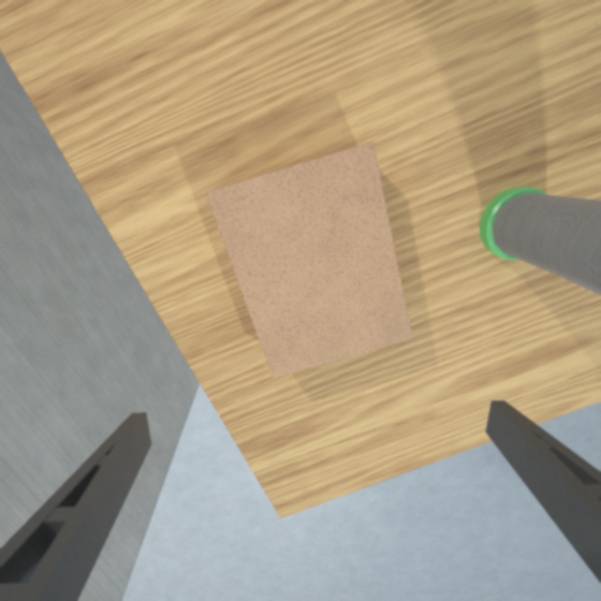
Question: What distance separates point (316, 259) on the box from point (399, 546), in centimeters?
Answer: 187.5

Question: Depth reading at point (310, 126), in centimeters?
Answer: 42.7

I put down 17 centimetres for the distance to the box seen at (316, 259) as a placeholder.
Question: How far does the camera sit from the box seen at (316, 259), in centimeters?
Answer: 40.2

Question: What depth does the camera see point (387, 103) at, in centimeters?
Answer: 42.4

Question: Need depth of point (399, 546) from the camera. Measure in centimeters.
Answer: 175.9

